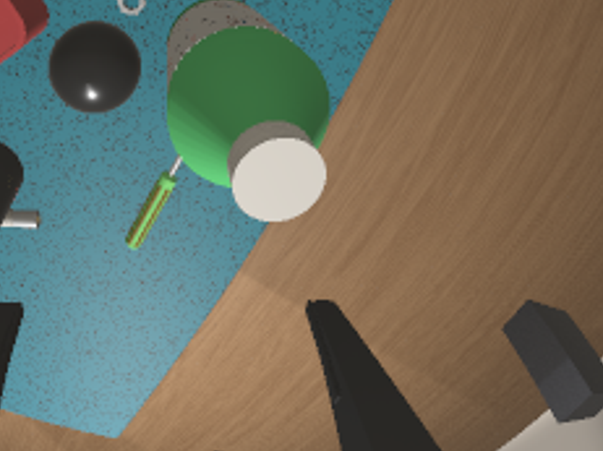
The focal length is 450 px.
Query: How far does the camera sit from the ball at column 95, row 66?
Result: 0.205 m
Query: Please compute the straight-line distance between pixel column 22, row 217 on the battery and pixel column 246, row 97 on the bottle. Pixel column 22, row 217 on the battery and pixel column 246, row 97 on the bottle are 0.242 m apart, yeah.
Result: 0.242 m
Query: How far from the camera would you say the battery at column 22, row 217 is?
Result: 0.29 m
